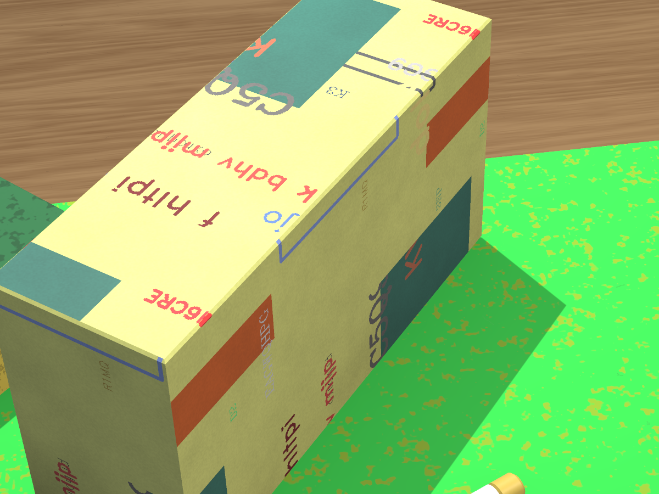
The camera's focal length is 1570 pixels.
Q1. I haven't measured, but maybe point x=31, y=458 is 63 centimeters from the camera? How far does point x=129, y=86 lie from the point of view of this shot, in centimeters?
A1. 223.9 centimeters

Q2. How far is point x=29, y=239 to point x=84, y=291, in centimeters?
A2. 10.5 centimeters

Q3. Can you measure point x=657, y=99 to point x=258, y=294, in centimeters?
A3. 183.3 centimeters

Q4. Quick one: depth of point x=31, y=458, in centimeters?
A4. 46.1 centimeters

